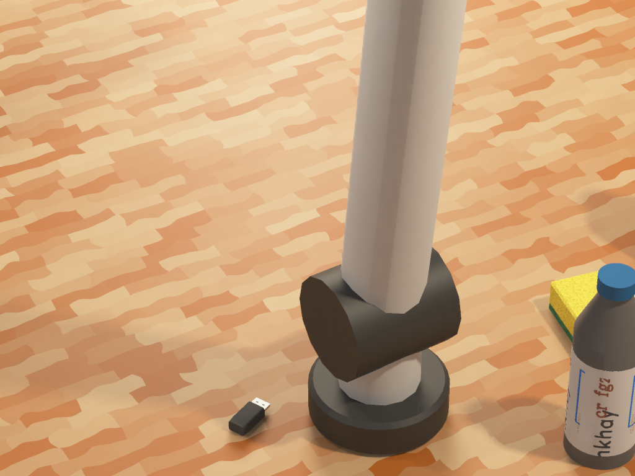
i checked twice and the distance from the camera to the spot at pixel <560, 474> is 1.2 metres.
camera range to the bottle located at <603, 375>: 1.16 metres.
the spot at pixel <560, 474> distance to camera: 1.2 metres.
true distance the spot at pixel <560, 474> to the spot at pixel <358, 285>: 0.18 metres.
